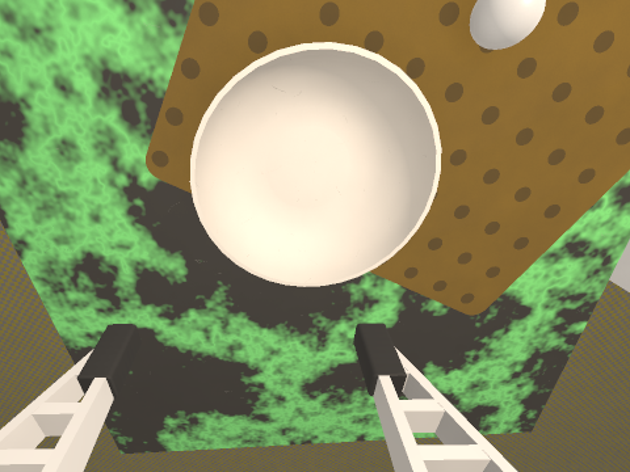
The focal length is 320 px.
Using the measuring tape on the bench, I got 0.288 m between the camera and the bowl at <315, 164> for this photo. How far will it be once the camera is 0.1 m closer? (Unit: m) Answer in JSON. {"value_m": 0.188}
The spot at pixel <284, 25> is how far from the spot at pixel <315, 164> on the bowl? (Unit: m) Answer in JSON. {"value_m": 0.109}
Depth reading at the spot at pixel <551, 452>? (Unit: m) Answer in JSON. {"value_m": 2.337}
